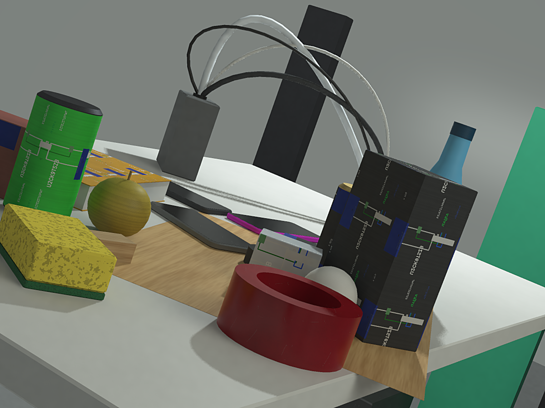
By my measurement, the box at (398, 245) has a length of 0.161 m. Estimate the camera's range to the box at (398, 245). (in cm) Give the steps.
True size ≈ 16.1 cm (as stated)
Edges: (357, 337), (422, 168)
Size in the image = √((422 − 357)² + (337 − 168)²) = 181 px
Focal length ≈ 900 px
Distance = focal length × true size / size in the image = 900 × 16.1 / 181 = 80.1 cm
